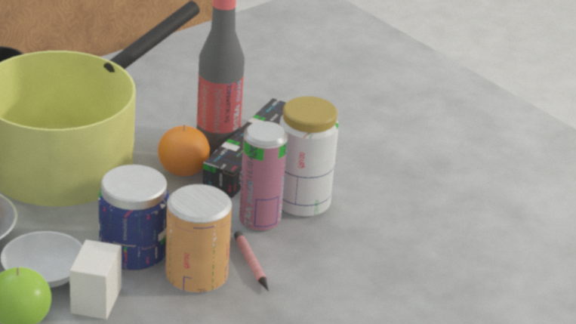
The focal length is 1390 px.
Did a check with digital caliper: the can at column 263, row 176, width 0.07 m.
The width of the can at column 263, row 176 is 0.07 m.
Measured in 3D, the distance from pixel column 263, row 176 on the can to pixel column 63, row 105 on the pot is 0.48 m.
